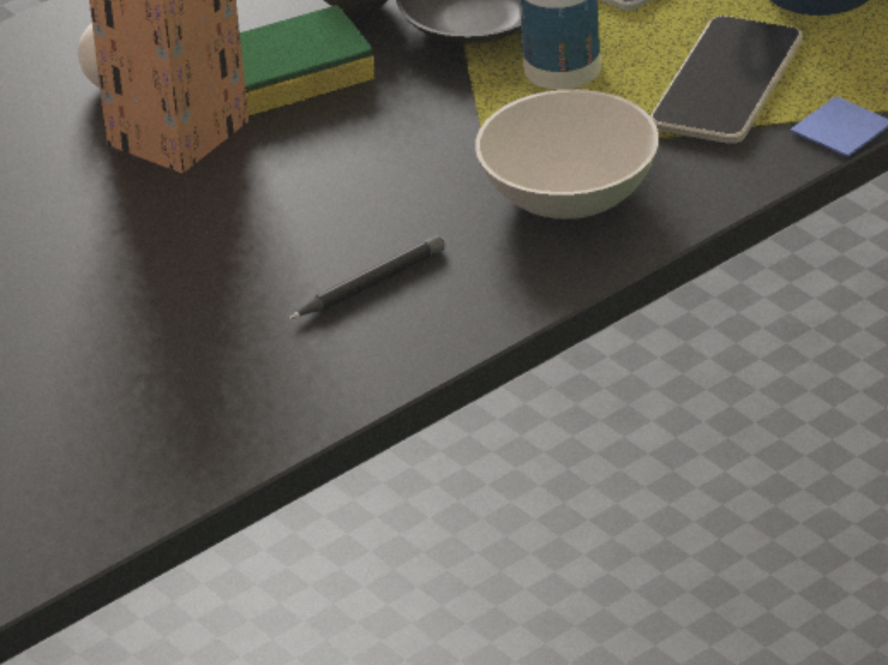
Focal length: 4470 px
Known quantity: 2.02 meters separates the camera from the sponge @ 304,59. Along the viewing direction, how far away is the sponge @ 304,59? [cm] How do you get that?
Distance from the camera = 202.0 cm (your figure)
So the depth is 202.0 cm.
